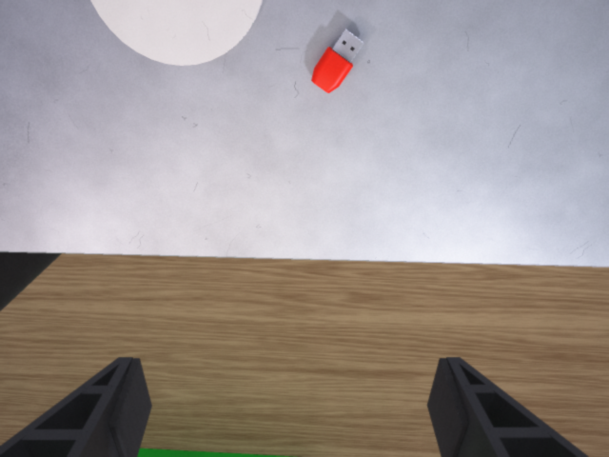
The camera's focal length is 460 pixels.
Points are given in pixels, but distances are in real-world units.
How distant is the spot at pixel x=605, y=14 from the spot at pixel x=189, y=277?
125.3 centimetres
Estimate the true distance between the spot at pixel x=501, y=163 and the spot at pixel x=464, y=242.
5.5 centimetres
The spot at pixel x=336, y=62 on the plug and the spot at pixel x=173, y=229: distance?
15.1 centimetres
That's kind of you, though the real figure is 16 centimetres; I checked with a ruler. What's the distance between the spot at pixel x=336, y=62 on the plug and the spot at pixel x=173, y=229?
16 centimetres
